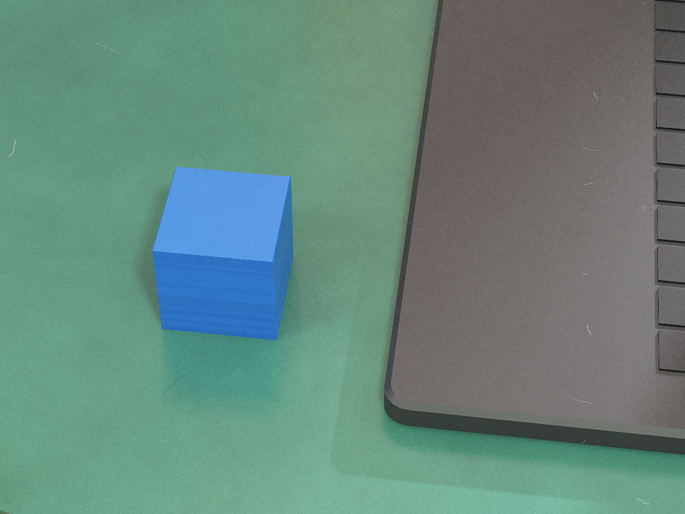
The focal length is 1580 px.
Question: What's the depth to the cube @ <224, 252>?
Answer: Around 19.5 inches.

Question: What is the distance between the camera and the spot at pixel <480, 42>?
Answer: Around 24 inches.

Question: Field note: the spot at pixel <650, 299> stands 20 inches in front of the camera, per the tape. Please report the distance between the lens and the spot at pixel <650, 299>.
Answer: 20 inches.

